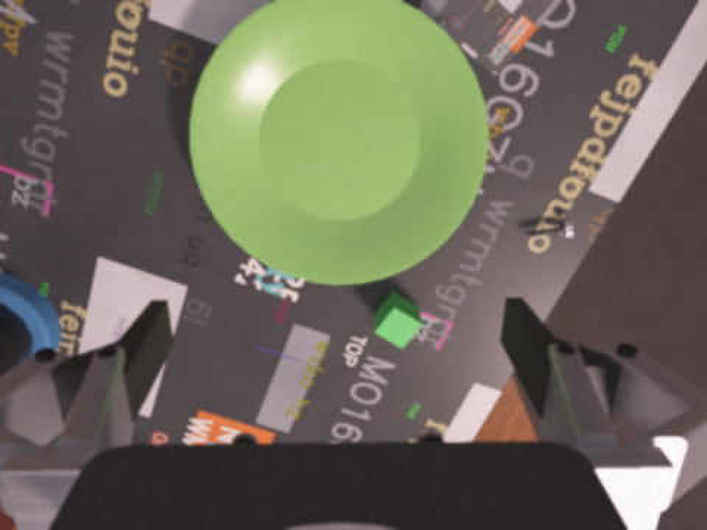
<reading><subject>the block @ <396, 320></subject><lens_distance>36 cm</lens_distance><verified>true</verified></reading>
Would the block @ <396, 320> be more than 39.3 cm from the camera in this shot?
no
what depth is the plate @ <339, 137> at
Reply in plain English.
Along the camera's viewing axis, the plate @ <339, 137> is 33 cm out.
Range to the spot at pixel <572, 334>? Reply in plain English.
The z-distance from the camera to the spot at pixel <572, 334> is 84.6 cm.
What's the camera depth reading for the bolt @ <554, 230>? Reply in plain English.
The camera is separated from the bolt @ <554, 230> by 34.9 cm.
